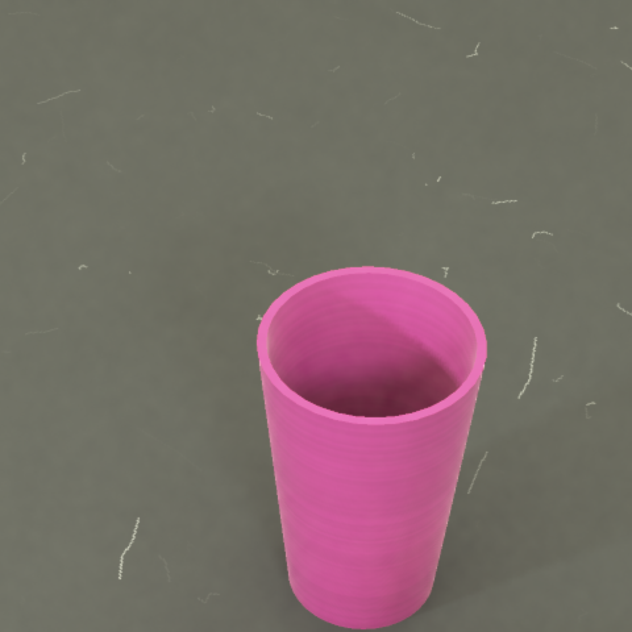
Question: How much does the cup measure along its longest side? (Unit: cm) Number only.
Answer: 12.2

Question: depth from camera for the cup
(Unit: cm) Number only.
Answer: 69.4

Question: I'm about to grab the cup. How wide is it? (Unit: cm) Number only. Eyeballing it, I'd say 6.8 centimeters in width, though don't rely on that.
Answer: 6.3

